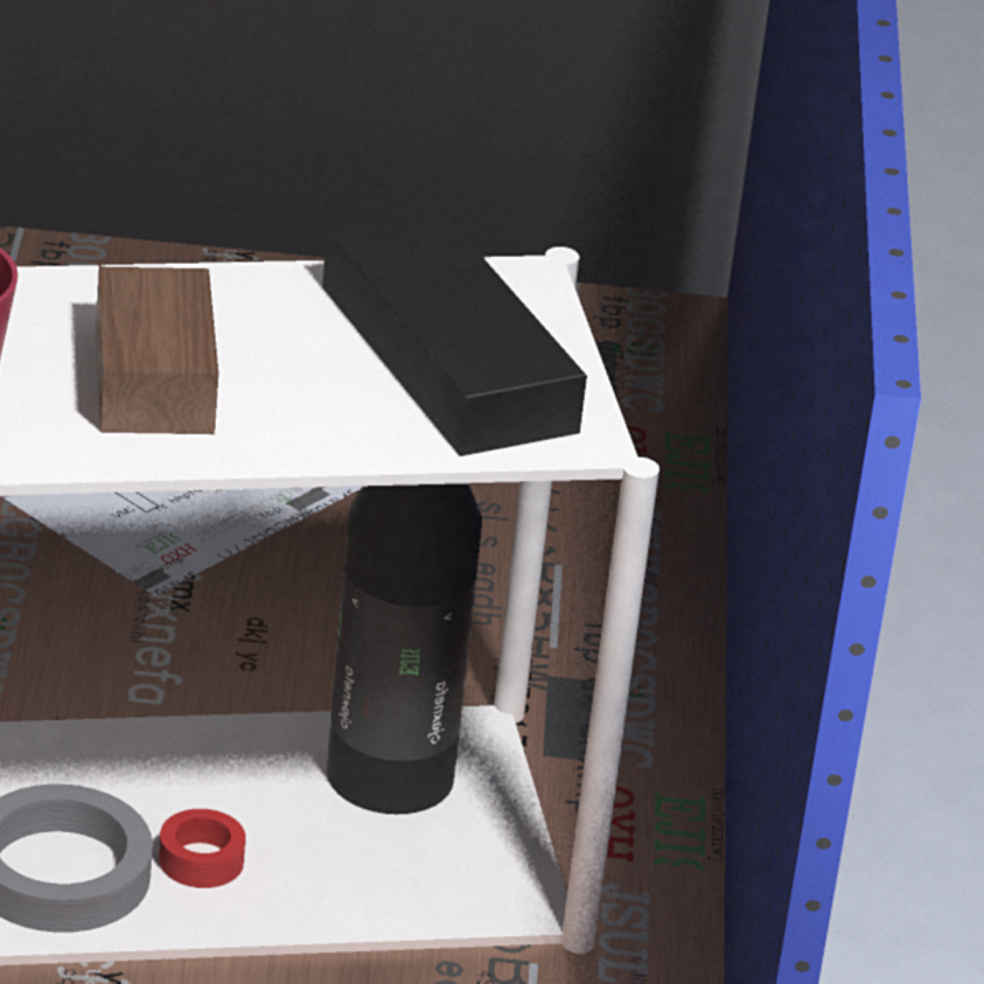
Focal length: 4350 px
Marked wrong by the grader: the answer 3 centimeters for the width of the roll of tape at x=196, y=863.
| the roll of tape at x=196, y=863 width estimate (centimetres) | 5 |
